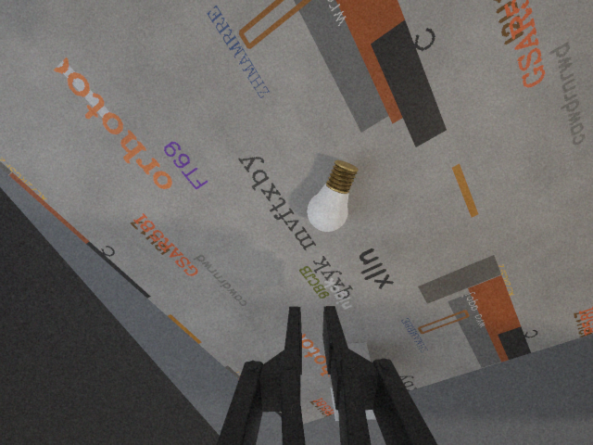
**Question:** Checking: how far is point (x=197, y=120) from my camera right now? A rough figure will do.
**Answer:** about 15 centimeters

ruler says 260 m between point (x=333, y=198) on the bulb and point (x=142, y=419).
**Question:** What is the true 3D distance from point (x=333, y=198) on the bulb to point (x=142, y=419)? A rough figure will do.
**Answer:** About 258 centimeters, going by the photo. Is 260 m a typo?

